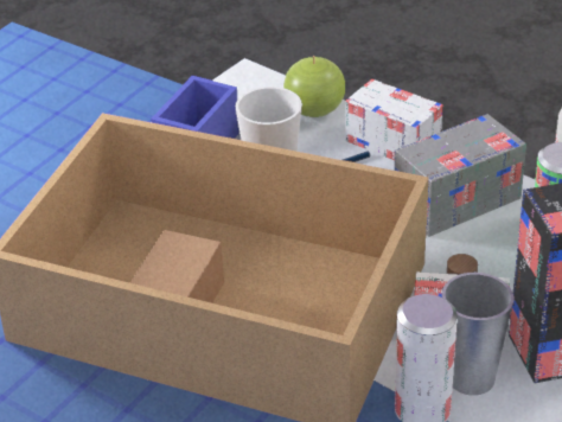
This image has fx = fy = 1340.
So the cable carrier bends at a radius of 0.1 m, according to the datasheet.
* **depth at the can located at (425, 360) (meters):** 1.24
